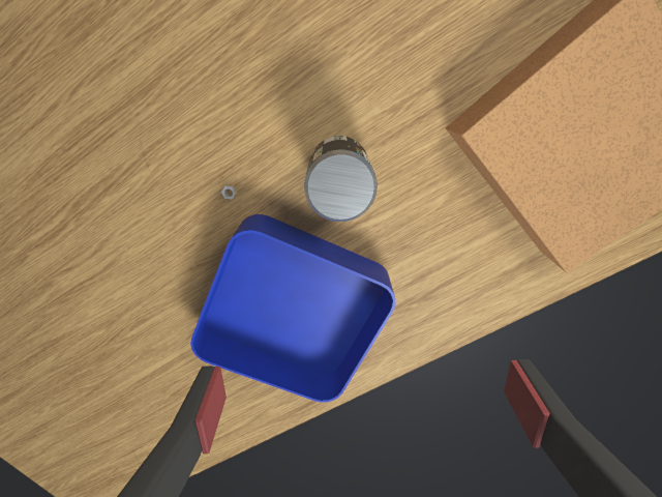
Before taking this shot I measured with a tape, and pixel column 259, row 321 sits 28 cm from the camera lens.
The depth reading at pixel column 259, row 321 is 28 cm.
